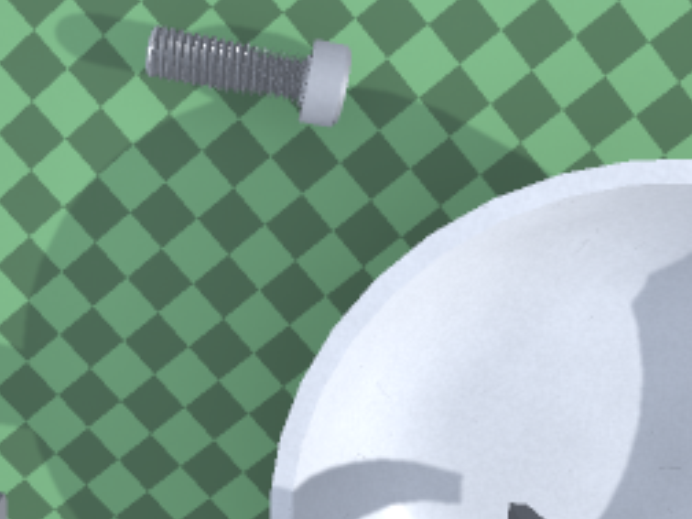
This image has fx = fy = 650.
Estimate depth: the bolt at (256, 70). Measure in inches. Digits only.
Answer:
3.7
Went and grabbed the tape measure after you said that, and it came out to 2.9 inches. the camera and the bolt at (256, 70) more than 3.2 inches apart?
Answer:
No.
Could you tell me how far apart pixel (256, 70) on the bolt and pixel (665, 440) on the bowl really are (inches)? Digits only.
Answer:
2.8
